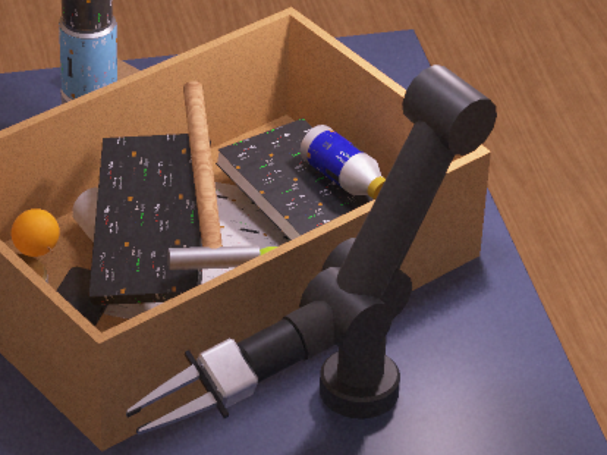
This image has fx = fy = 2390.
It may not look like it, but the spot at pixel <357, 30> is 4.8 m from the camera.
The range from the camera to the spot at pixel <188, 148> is 3.11 m.
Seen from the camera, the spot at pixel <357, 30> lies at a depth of 4.8 m.
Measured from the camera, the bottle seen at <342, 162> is 3.17 m away.
